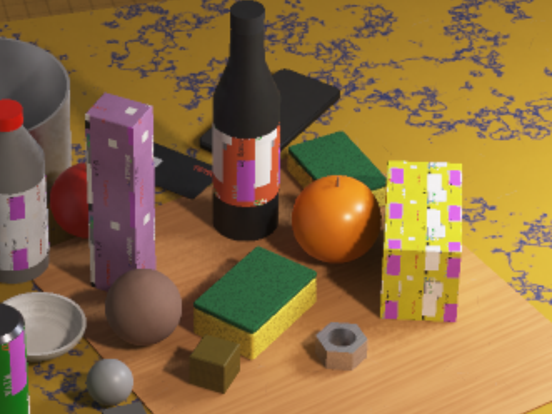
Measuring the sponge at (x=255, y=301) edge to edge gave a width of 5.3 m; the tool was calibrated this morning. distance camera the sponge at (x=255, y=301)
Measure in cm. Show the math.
5.3 m can't be right, so I'll go by the picture.
Actual size ≈ 7.1 cm
Edge pixels: (228, 272), (282, 331)
Size in pixels = sqrt((282 - 228)^2 + (331 - 272)^2) = 80 px
Focal length ≈ 2710 px
Depth = focal length * actual size / size in pixels = 2710 * 7.1 / 80 = 240.5 cm
